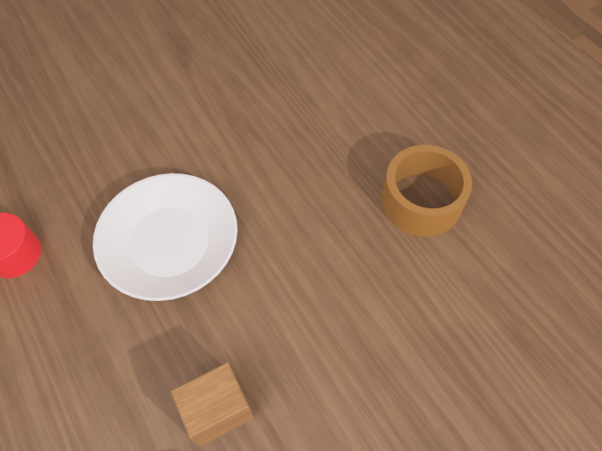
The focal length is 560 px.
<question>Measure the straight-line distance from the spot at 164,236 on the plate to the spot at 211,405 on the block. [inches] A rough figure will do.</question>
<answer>9 inches.</answer>
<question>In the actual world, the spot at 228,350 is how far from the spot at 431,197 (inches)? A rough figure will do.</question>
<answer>12 inches.</answer>
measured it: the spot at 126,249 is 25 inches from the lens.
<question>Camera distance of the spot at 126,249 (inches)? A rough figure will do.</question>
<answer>25 inches.</answer>
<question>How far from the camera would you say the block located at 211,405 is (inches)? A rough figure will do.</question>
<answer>20 inches.</answer>
